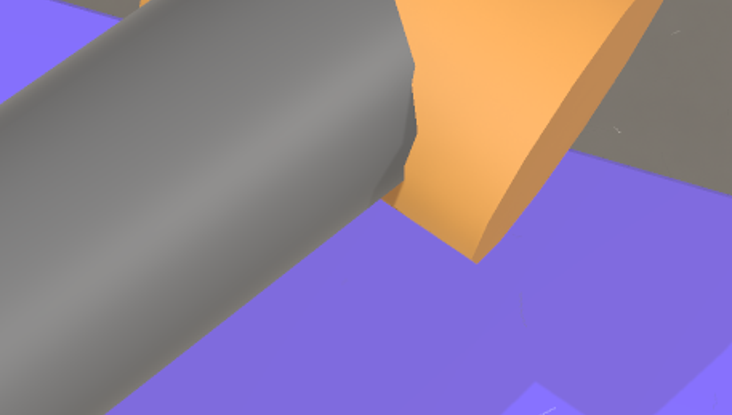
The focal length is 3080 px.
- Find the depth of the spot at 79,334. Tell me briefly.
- Roughly 74.4 cm from the viewpoint.
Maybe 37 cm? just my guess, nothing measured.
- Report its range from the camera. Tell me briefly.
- Close to 74.4 cm.
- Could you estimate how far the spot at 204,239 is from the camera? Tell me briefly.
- That's 76.6 cm.
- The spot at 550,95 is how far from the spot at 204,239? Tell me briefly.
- I'd say 10.1 cm.
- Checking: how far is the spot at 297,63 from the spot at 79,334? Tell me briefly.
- Around 9.6 cm.
